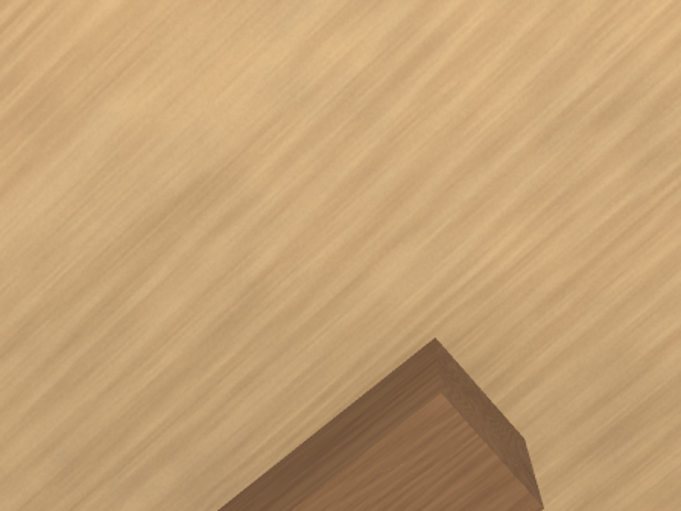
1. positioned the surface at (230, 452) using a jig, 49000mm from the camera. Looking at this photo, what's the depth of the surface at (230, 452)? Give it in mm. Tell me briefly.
49000mm can't be right. It looks like about 265mm.
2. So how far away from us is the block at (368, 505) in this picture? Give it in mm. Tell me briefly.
It's about 225mm away.
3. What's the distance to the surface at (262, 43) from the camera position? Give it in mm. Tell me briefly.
Around 238mm.
